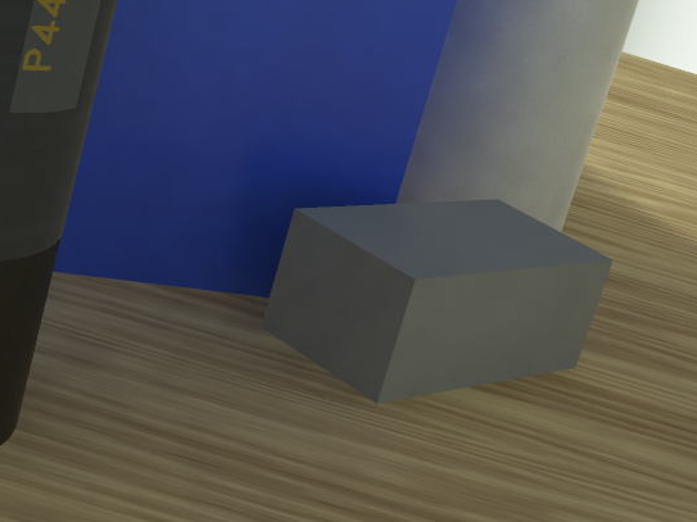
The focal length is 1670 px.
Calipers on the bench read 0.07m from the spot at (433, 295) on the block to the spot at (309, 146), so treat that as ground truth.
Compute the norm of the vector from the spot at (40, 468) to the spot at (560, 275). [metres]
0.19

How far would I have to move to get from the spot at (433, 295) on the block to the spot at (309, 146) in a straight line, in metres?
0.07

